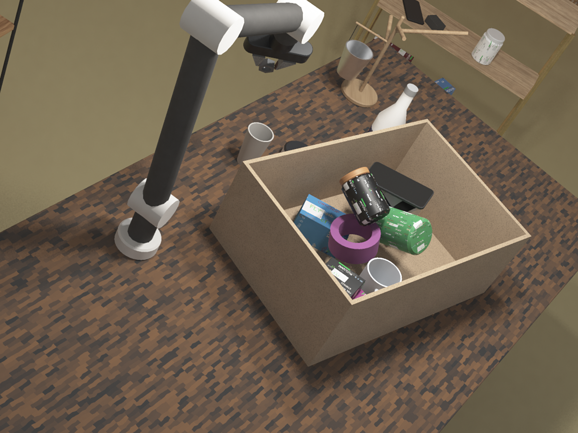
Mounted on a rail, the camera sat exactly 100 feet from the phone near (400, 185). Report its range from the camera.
Roughly 7.7 feet. The 100 feet figure must have the wrong number or unit.

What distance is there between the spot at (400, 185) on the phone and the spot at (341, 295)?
It comes to 1.5 feet.

